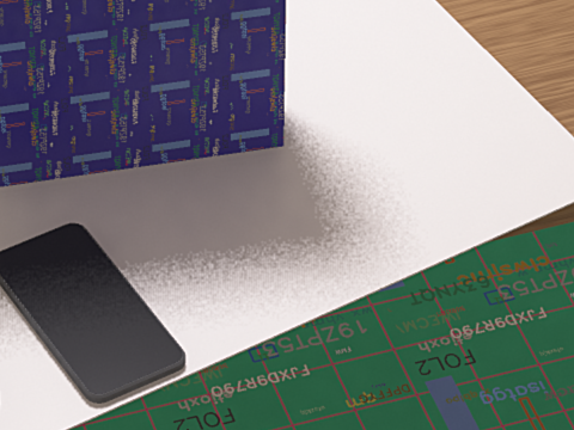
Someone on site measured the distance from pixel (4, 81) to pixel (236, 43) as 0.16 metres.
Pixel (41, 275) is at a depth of 2.28 metres.
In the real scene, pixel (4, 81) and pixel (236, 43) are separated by 0.16 metres, point to point.
